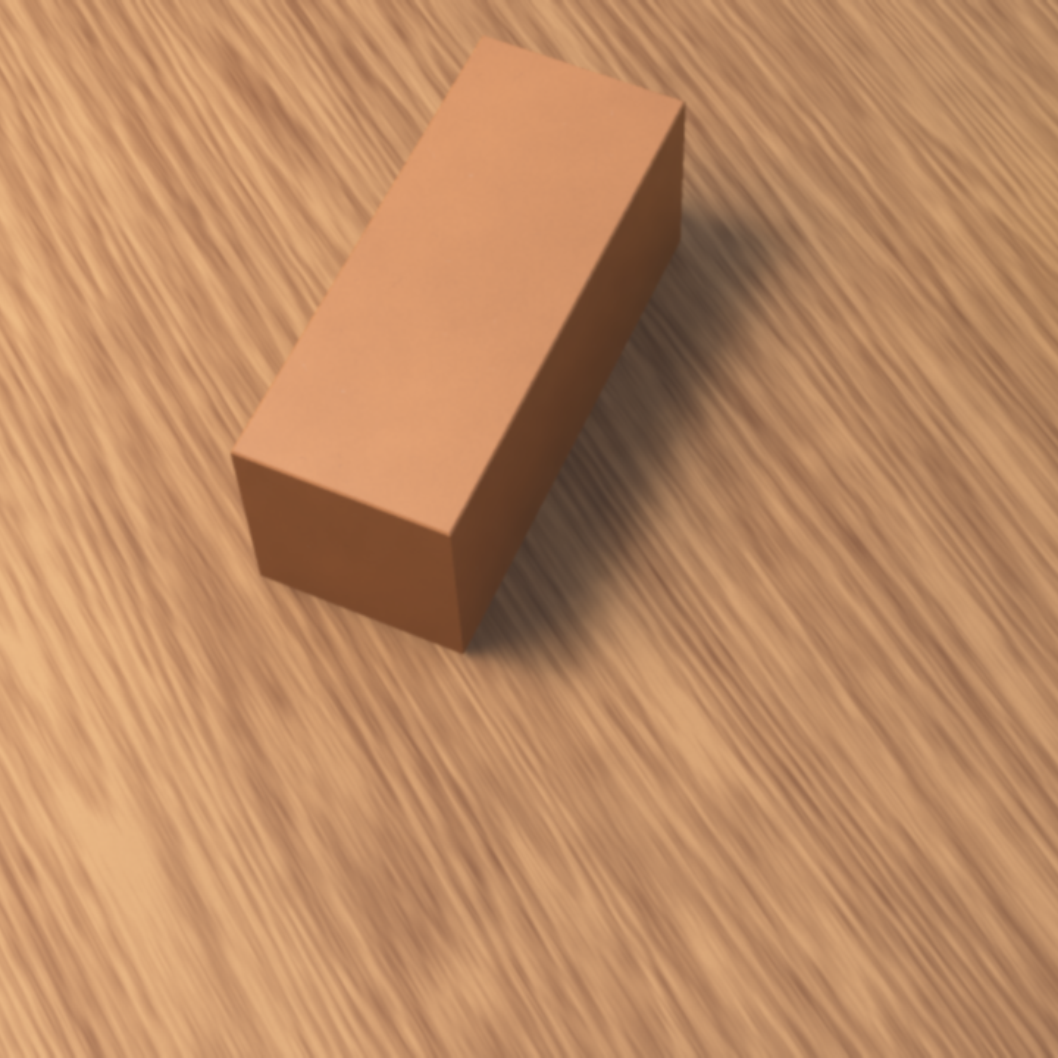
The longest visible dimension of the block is 12 centimeters.
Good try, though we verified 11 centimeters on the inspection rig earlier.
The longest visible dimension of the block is 11 centimeters.
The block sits 44 centimeters from the camera.
